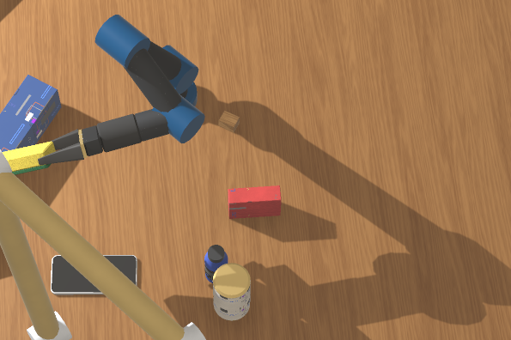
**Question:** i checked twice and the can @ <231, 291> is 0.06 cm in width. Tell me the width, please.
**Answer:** It looks closer to 0.06 m, so I'd double-check that 0.06 cm.

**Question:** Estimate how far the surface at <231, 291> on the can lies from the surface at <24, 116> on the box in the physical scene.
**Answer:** ~0.54 m.

